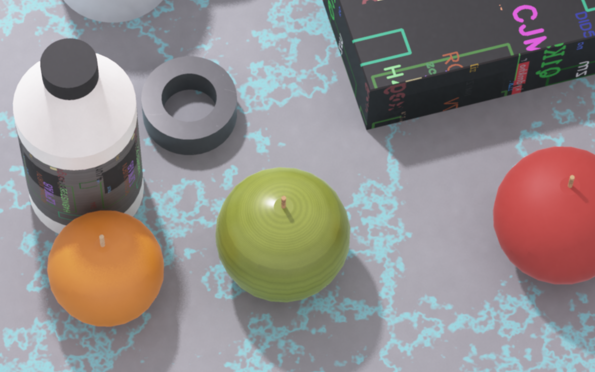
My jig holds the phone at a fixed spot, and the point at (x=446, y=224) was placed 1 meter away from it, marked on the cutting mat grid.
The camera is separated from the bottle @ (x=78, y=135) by 0.92 meters.
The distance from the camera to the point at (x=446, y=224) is 1 meter.
